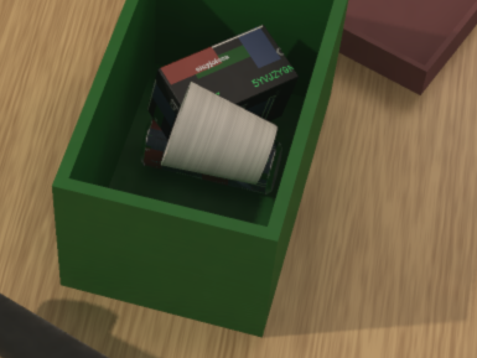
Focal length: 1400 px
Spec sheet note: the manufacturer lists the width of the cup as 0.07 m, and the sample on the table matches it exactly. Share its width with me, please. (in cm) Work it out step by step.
Physical span = 7.0 cm, as given
So the width is 7.0 cm.
